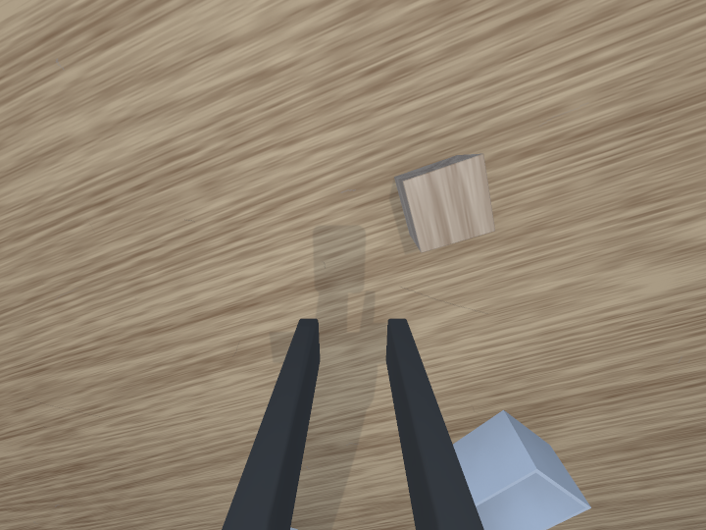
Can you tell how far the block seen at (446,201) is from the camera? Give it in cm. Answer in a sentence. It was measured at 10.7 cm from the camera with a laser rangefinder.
Along the camera's viewing axis, the block seen at (446,201) is 10.7 cm out.
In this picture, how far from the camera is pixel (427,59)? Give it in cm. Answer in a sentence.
Relative to the camera, pixel (427,59) sits at a depth of 11.6 cm.
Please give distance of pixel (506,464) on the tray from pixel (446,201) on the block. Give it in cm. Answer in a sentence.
The 3D distance between pixel (506,464) on the tray and pixel (446,201) on the block comes to 17 cm.
